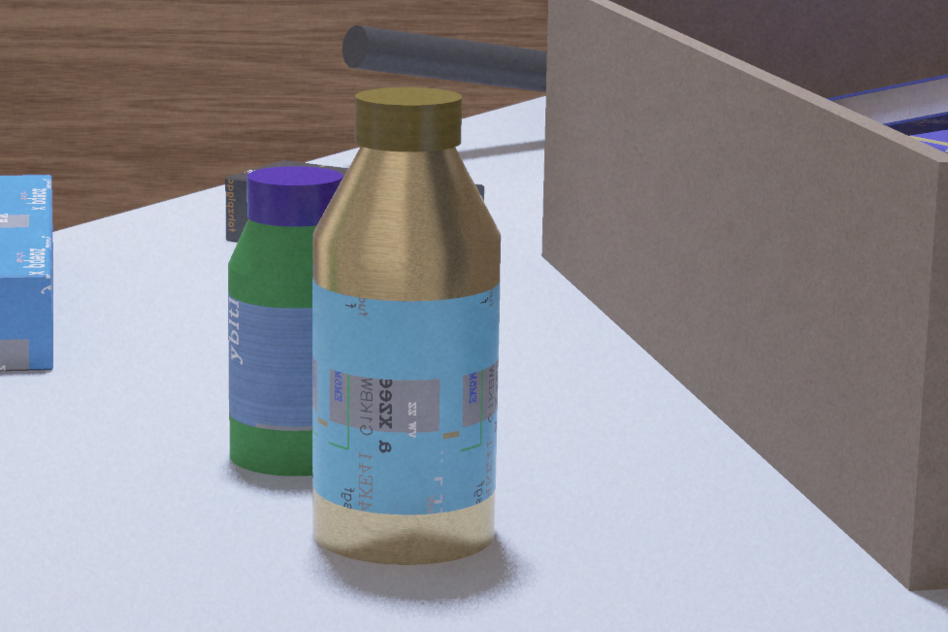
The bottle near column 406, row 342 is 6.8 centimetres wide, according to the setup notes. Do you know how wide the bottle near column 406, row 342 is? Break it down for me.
Real size = 6.8 cm (from the question)
There's nothing to calculate: the width is 6.8 cm.
